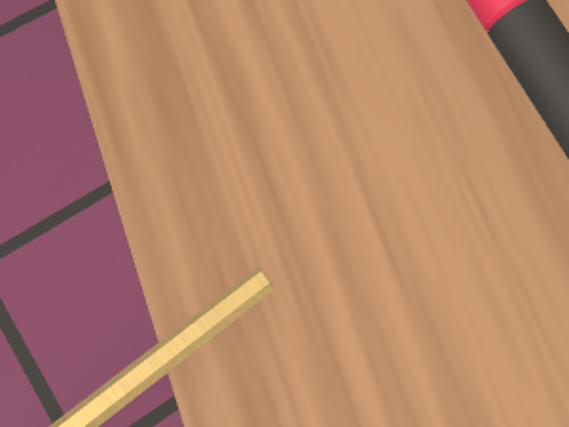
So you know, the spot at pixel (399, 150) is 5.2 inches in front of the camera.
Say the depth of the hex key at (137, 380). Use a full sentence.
The z-distance from the camera to the hex key at (137, 380) is 4.6 inches.

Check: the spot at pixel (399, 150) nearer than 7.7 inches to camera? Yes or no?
yes

